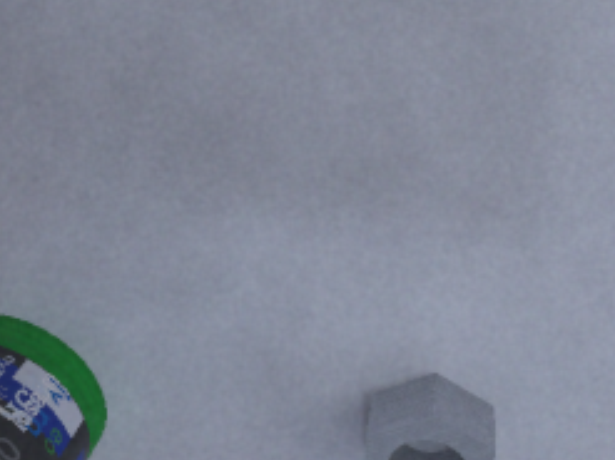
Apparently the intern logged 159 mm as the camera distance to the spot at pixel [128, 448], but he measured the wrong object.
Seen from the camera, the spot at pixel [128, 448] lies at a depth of 279 mm.
